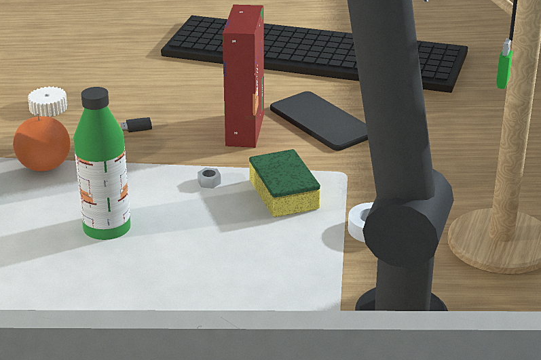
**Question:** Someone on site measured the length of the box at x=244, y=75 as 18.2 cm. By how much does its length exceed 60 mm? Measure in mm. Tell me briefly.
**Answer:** That comes to 122 mm.

